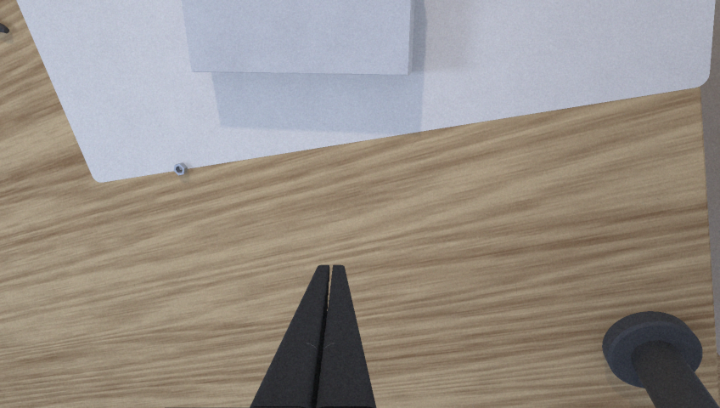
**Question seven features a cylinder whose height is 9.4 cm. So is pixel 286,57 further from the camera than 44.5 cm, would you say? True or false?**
False.

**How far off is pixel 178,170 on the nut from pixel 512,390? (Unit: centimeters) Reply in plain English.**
As the crow flies, pixel 178,170 on the nut to pixel 512,390 is 49 cm.

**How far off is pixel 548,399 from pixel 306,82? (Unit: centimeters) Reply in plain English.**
Going straight from pixel 306,82 to pixel 548,399 covers 47.5 cm.

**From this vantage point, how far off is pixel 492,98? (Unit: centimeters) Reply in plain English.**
Relative to the camera, pixel 492,98 sits at a depth of 39.9 cm.

